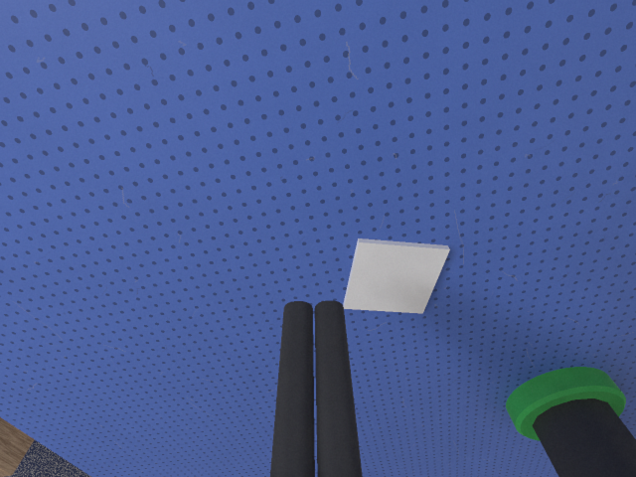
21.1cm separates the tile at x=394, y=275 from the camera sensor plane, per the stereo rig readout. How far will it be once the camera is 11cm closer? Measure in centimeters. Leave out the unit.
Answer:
10.1
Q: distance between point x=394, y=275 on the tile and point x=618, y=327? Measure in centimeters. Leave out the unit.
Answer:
18.8
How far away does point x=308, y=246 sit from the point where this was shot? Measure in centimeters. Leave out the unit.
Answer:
20.1
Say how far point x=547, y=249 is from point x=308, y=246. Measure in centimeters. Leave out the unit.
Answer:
14.8
